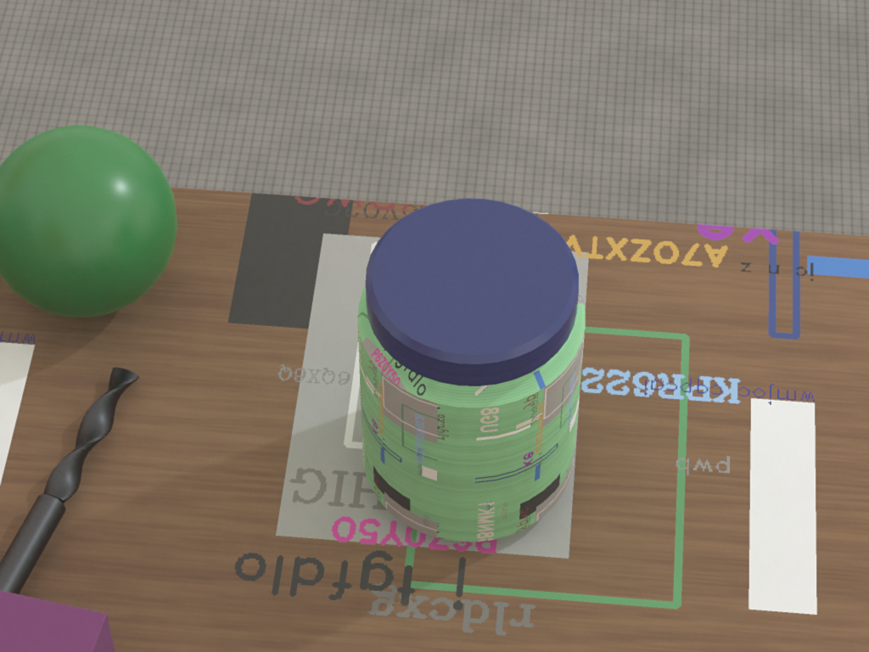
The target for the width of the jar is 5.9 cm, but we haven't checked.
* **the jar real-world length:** 11.4 cm.
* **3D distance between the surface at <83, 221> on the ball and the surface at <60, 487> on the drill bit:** 8.9 cm.
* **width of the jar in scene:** 6.9 cm.
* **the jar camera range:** 69.6 cm.
